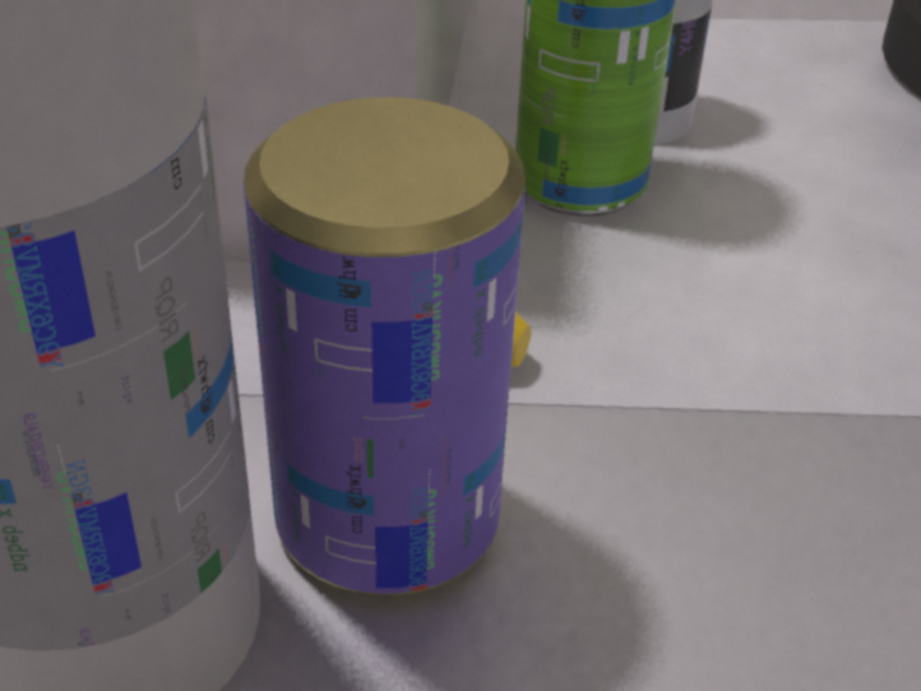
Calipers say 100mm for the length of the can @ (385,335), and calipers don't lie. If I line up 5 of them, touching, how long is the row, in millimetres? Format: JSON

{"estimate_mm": 500}

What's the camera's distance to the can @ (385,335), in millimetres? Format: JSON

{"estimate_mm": 222}

